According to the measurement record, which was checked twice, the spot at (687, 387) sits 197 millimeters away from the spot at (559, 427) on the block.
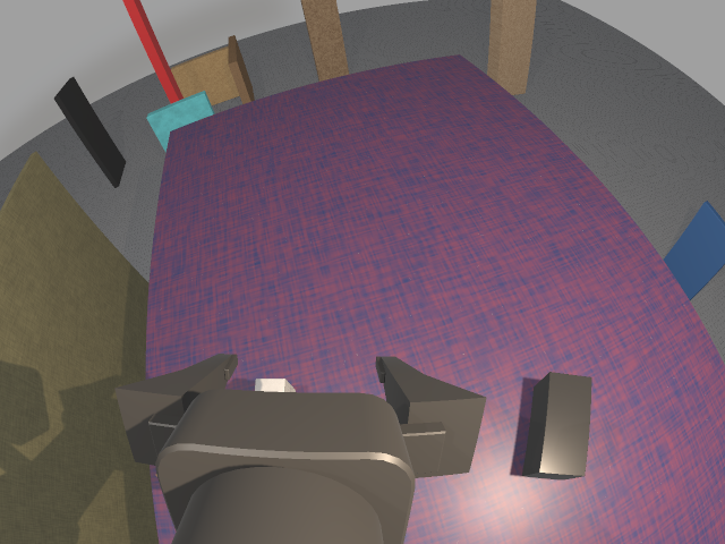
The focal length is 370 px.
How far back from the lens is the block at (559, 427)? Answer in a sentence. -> The distance from the camera to the block at (559, 427) is 246 millimeters.
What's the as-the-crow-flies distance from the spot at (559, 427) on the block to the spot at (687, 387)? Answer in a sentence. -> Measured in 3D, the distance from the spot at (559, 427) on the block to the spot at (687, 387) is 197 millimeters.
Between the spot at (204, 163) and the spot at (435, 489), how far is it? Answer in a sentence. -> The spot at (435, 489) and the spot at (204, 163) are 560 millimeters apart.
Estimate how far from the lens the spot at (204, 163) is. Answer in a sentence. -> The depth of the spot at (204, 163) is 552 millimeters.
